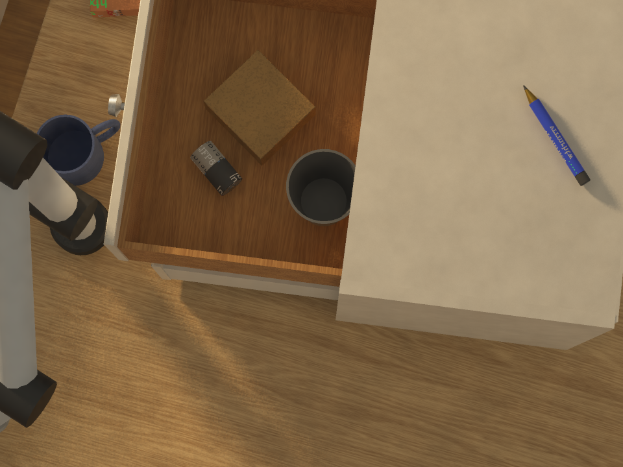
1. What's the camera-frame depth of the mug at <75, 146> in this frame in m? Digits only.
2.05
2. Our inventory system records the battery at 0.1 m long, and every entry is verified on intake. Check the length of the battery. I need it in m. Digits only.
0.1
